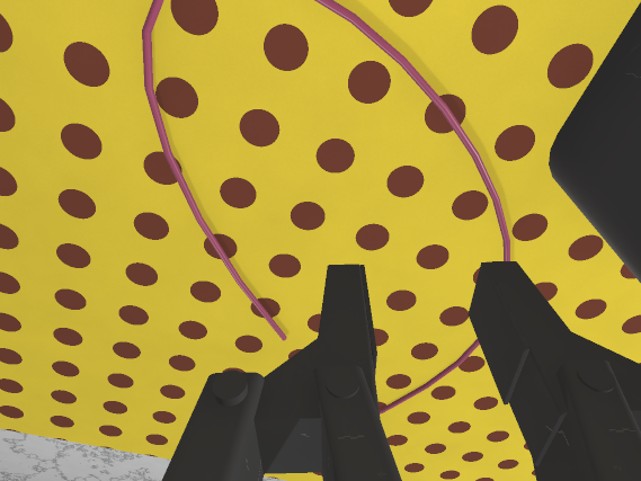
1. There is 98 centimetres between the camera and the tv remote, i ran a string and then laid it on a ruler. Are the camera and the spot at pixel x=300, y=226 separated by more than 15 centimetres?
yes
